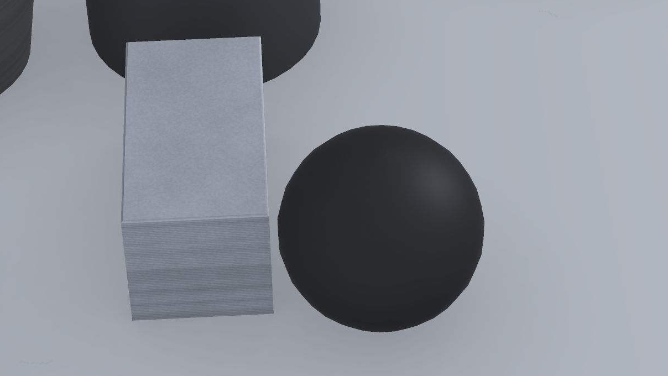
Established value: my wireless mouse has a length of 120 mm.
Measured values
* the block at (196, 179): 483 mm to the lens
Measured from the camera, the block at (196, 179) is 483 mm away.
